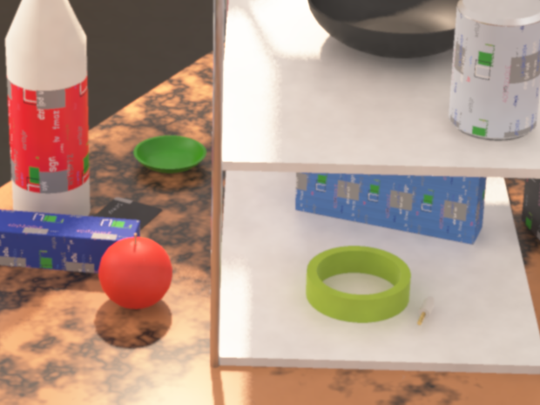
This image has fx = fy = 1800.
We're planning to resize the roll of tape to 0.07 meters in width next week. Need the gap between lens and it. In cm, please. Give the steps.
True size ≈ 9.2 cm
Edges: (306, 284), (409, 284)
Size in pixels = 409 - 306 = 103 px
Depth = focal length * true size / size in pixels = 1800 * 9.2 / 103 = 160.8 cm
